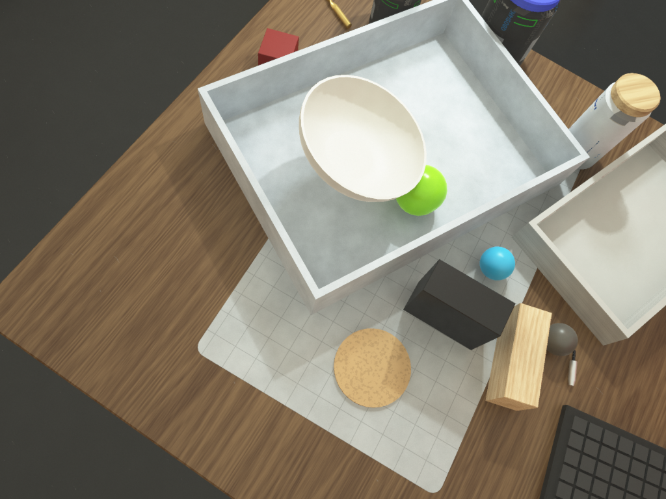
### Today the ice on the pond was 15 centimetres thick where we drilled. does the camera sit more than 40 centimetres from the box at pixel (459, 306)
Yes.

